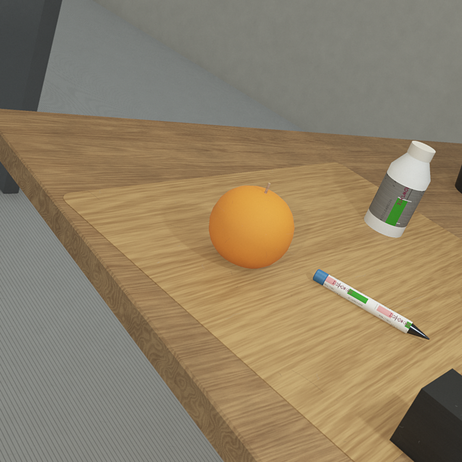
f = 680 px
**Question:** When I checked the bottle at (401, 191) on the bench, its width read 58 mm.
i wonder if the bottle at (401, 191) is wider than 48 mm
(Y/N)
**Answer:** Y.

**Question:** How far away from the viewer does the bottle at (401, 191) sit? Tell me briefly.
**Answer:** 916 mm from the camera.

